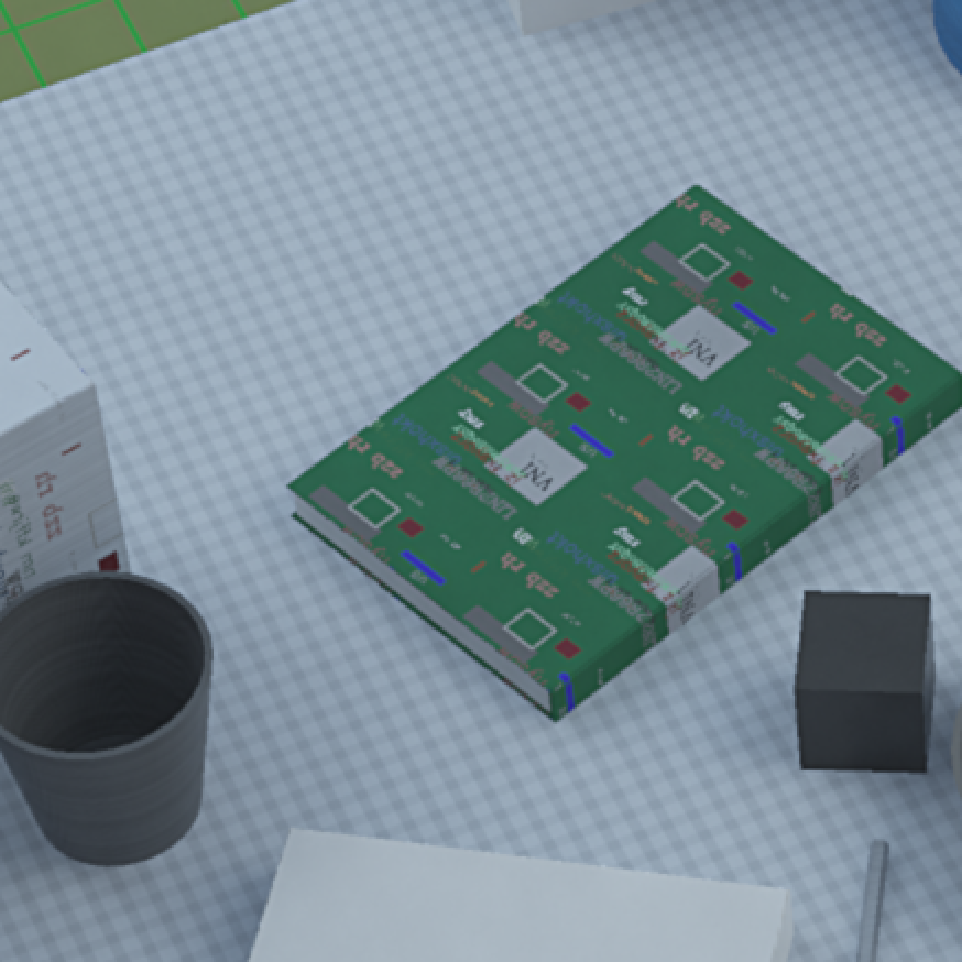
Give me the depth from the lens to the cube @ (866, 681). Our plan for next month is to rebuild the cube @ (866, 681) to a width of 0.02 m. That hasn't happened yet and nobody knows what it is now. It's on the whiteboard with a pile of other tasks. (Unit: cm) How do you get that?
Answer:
Real span ≈ 5.1 cm
Edges: (795, 681), (934, 681)
Apparent span = 934 − 795 = 139 px
Focal length ≈ 6710 px
Distance = focal length × real span ÷ apparent span = 6710 × 5.1 ÷ 139 = 246.2 cm
